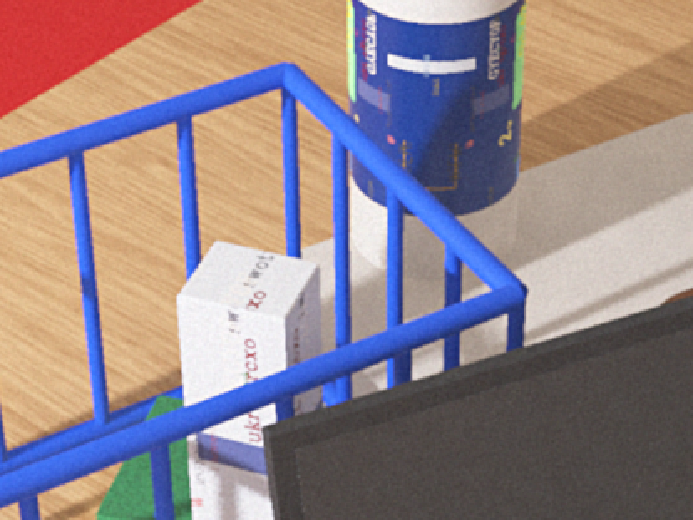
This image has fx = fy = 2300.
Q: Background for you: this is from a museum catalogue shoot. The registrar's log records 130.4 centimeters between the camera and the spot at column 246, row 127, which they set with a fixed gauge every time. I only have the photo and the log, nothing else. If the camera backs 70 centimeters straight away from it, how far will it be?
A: 200.4 centimeters
